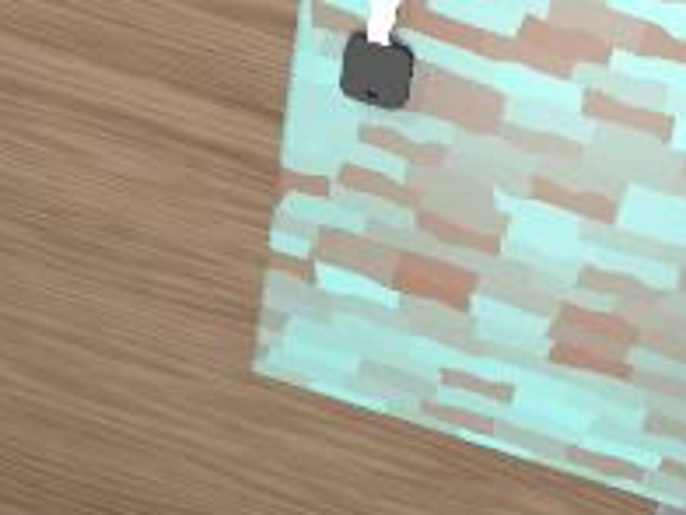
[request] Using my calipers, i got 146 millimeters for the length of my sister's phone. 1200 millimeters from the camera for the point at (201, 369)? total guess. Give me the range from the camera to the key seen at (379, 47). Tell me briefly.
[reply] Somewhere near 457 millimeters.
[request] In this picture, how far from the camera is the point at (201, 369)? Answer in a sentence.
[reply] It's roughly 1641 millimeters from the lens.
